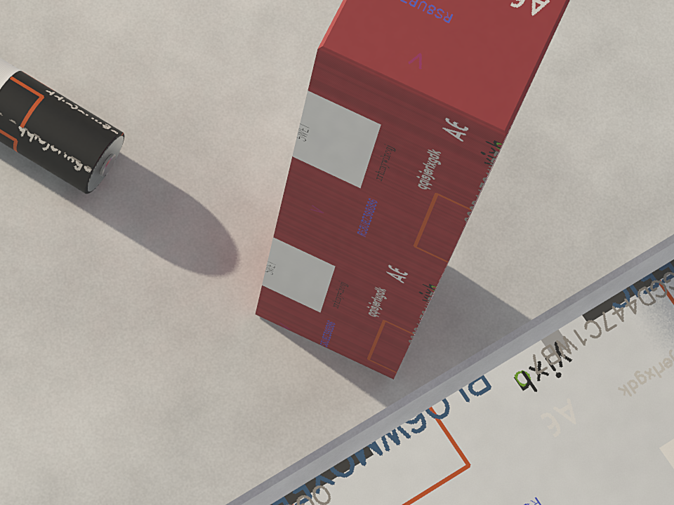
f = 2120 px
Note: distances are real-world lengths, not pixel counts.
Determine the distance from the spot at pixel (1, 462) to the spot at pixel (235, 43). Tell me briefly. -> They're about 14.8 cm apart.
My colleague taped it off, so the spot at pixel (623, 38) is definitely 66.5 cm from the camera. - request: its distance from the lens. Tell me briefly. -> You said it's 66.5 cm.
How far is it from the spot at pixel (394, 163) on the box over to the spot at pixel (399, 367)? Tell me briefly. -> 12.8 cm
